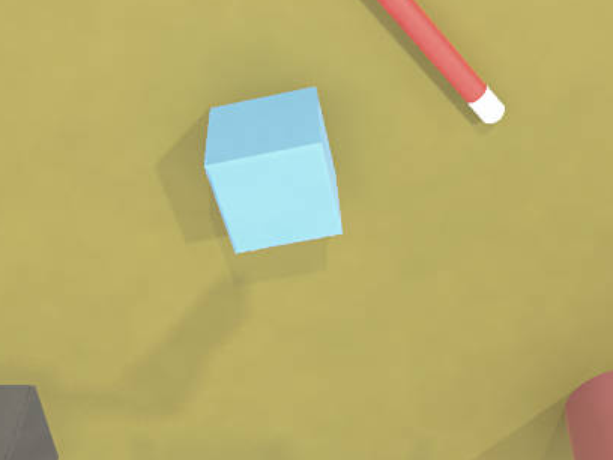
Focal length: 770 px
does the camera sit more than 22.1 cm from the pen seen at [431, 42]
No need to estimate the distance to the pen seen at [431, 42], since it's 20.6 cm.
no

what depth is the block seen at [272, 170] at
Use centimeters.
20.1 cm

